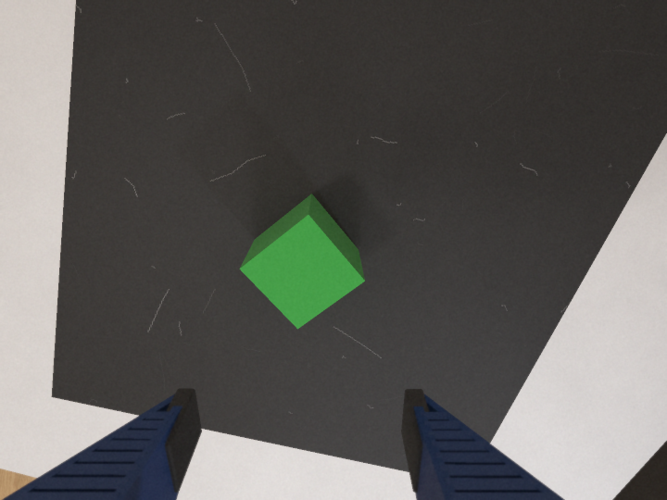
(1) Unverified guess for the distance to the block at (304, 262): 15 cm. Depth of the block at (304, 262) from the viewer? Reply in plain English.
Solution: Estimated at 22.6 cm.
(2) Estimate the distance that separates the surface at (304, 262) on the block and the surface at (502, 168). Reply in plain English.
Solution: 14.5 cm or so.
